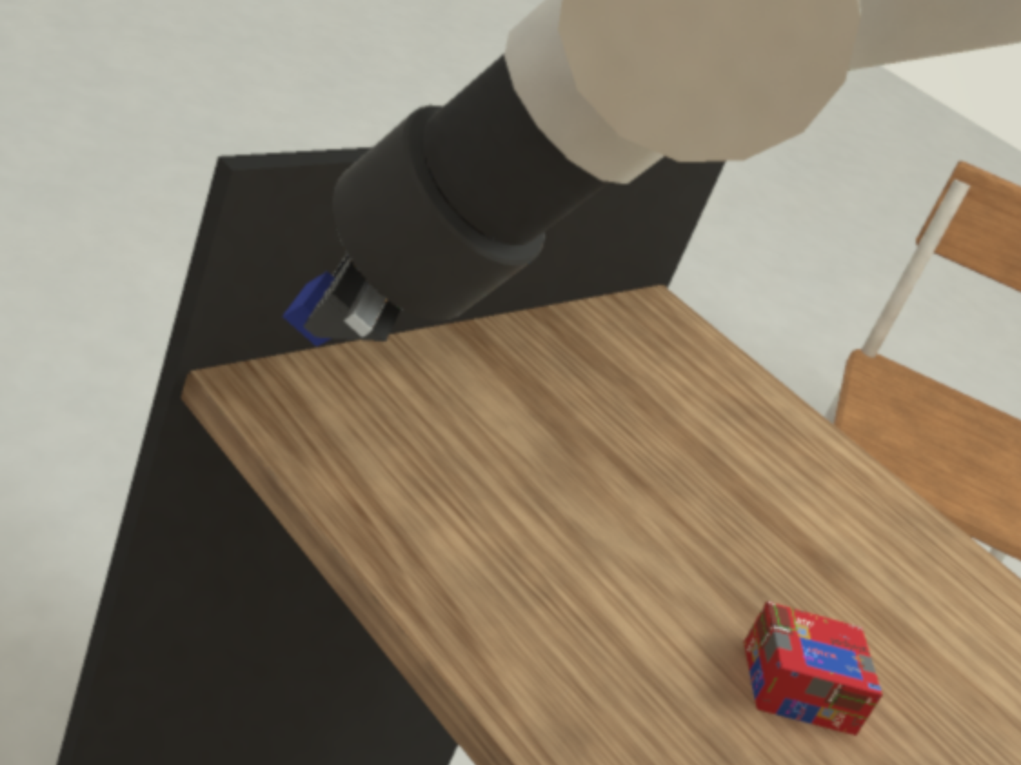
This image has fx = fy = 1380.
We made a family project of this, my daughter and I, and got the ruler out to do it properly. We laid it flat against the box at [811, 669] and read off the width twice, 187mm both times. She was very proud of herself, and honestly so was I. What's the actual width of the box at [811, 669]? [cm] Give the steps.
True span = 18.7 cm (as stated)
No estimate is needed, so the answer is 18.7 cm.
